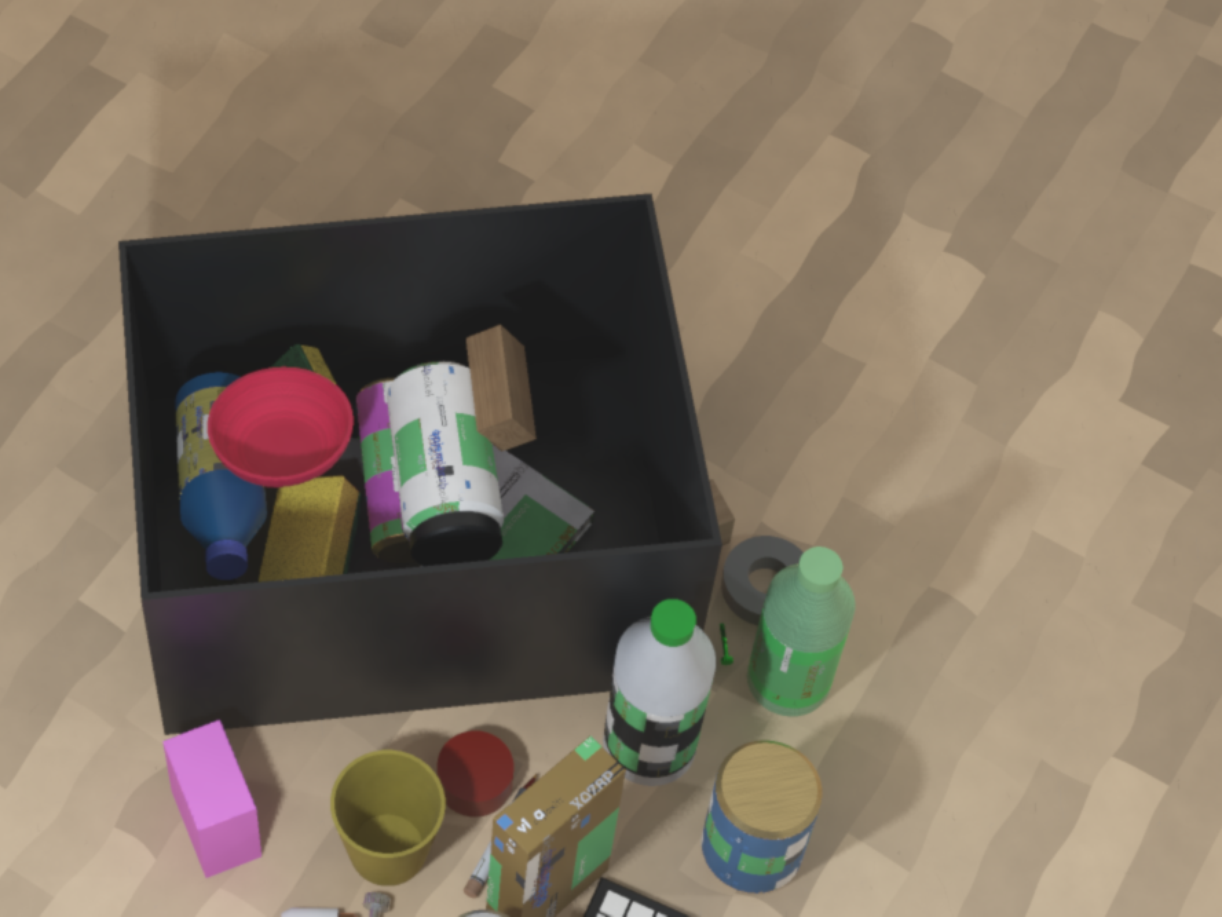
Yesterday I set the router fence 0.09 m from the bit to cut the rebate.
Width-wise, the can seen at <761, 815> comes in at 0.07 m.
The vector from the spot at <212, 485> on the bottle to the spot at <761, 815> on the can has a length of 0.46 m.
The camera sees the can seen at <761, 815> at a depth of 1.82 m.
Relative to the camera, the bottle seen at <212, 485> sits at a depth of 1.94 m.
